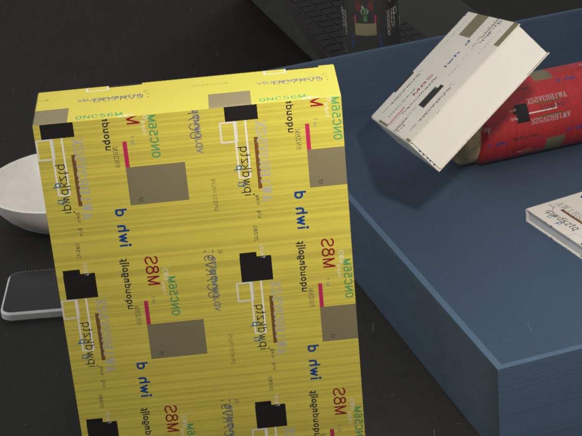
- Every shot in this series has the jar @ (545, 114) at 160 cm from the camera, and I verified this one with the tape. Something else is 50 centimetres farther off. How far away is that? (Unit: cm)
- 210 centimetres
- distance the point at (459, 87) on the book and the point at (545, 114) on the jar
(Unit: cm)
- ~19.8 centimetres
